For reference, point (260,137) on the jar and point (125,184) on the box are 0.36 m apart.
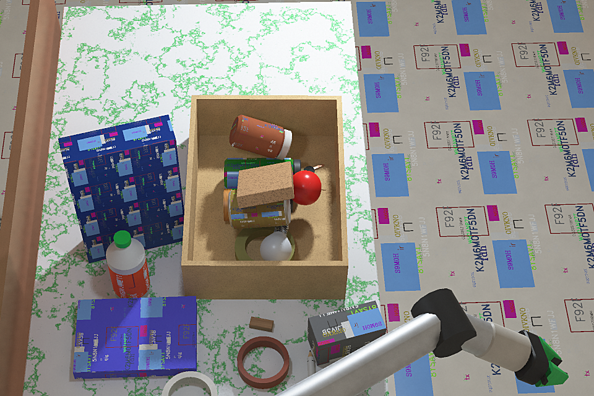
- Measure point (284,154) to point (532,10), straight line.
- 2.15 m.
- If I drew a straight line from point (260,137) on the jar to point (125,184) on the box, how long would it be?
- 0.36 m.
